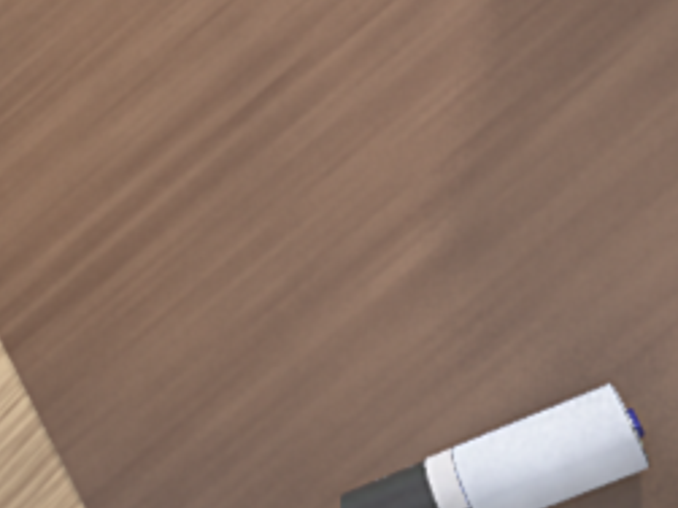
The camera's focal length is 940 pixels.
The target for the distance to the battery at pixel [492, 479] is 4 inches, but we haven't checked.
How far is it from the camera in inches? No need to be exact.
6 inches
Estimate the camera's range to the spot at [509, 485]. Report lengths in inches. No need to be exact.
6 inches
